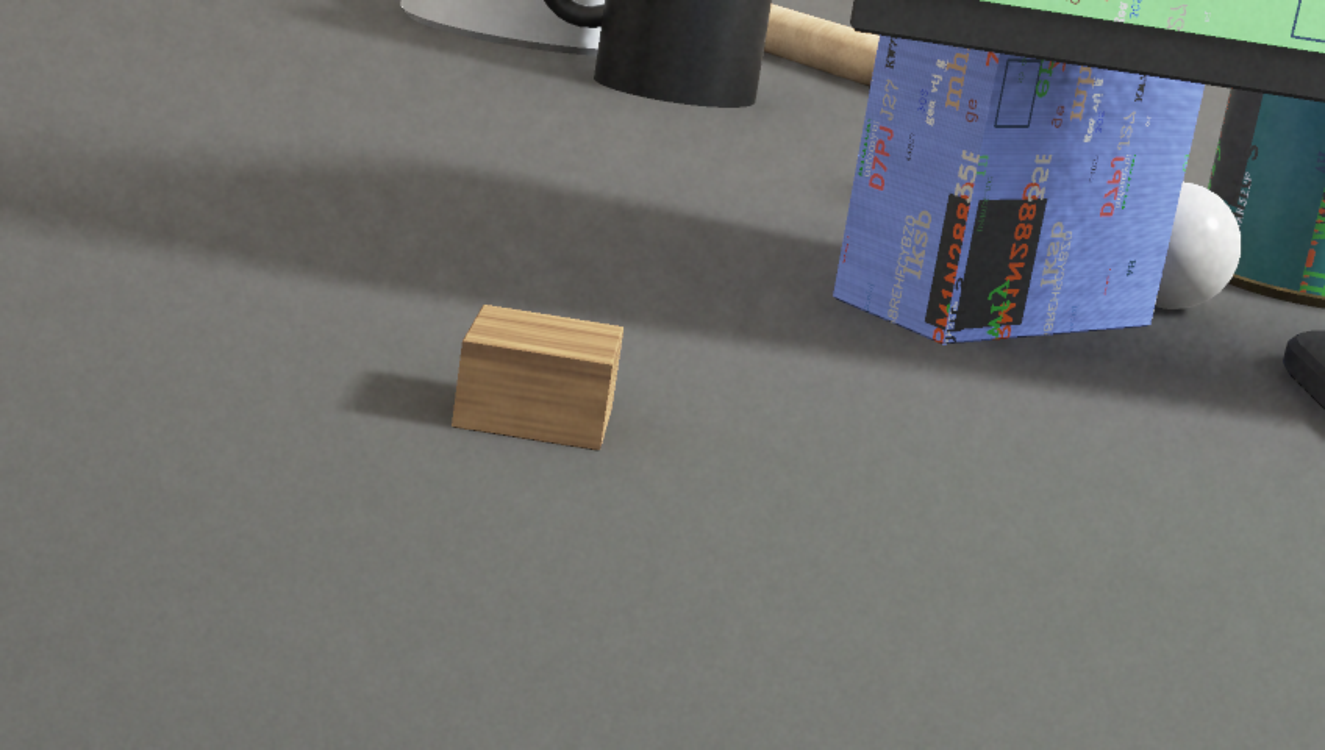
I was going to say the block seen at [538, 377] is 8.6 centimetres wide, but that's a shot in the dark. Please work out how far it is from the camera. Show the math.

Physical size ≈ 3.3 cm
Endpoints: (460, 364), (613, 389)
Size in pixels = √((613 − 460)² + (389 − 364)²) = 155 px
Focal length ≈ 2050 px
Depth = focal length × physical size ÷ size in pixels = 2050 × 3.3 ÷ 155 = 43.6 cm
